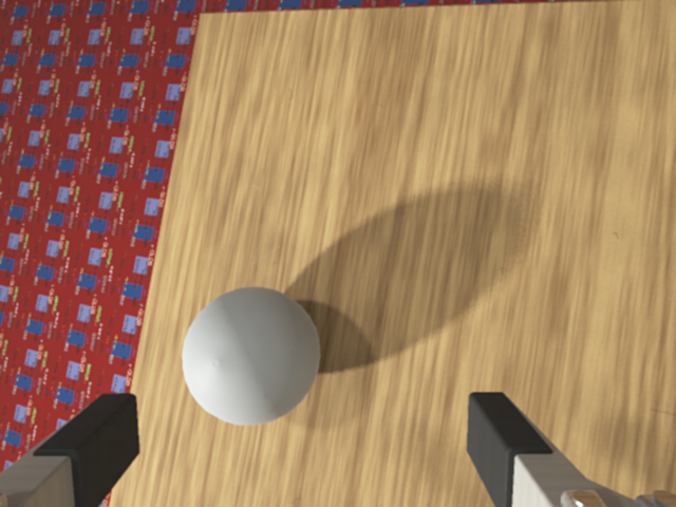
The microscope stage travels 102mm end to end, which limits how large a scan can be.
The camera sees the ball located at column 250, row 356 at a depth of 187mm.
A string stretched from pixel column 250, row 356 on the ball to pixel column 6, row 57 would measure 1874mm.
